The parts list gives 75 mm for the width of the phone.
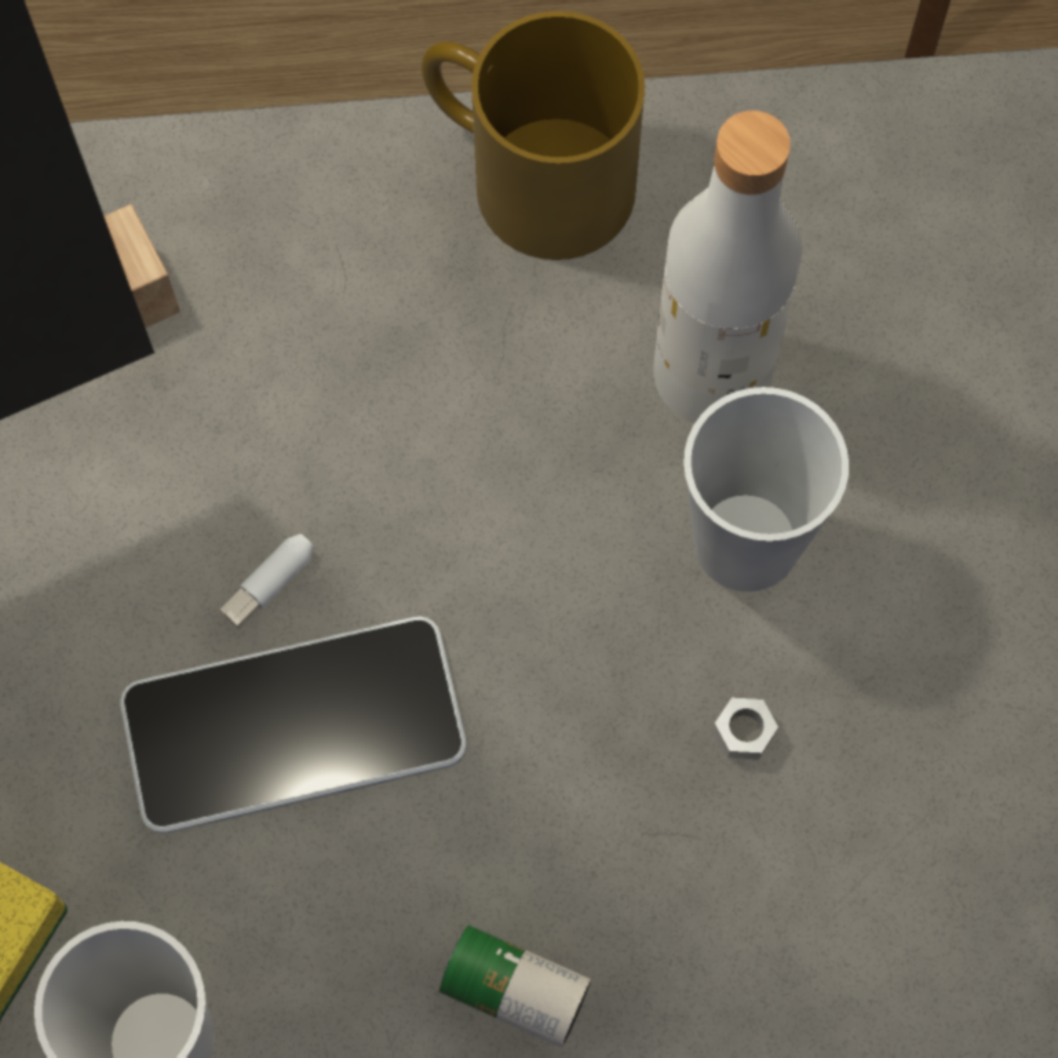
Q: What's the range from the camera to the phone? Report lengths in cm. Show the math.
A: Physical size ≈ 7.5 cm (given)
Endpoints: (273, 649), (308, 799)
Apparent size = sqrt((308 - 273)^2 + (799 - 649)^2) = 154 px
Focal length ≈ 2330 px
Depth = focal length * physical size / apparent size = 2330 * 7.5 / 154 = 113.5 cm
